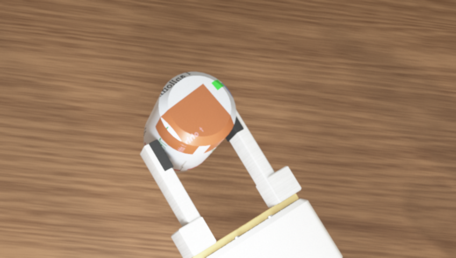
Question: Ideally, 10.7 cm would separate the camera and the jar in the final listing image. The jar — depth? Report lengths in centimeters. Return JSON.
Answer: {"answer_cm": 44.3}

